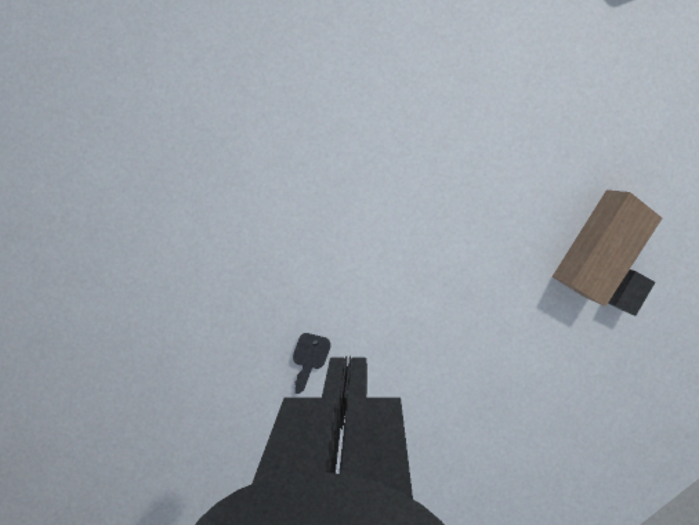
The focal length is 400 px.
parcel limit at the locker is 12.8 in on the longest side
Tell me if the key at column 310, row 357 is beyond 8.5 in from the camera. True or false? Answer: true
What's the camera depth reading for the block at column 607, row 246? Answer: about 10.8 in
